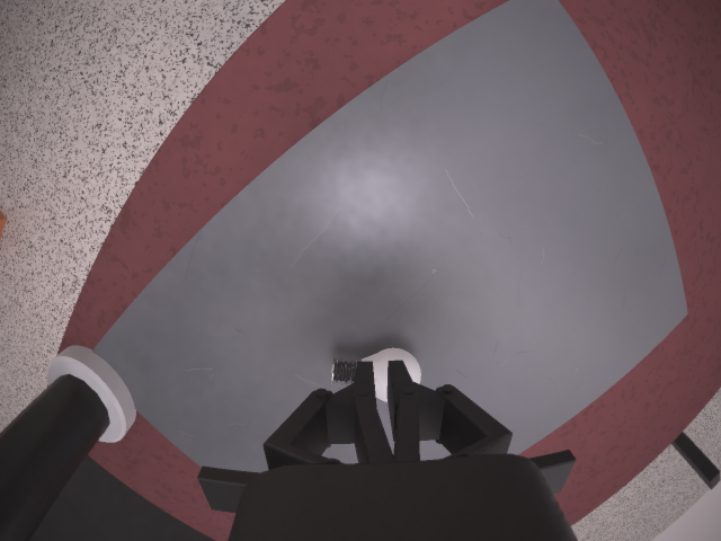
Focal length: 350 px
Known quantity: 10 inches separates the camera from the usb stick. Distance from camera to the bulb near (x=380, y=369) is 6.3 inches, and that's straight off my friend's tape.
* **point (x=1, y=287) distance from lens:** 34.8 inches.
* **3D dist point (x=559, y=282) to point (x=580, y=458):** 6.7 inches.
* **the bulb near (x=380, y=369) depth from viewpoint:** 6.3 inches.
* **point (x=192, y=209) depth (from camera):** 6.3 inches.
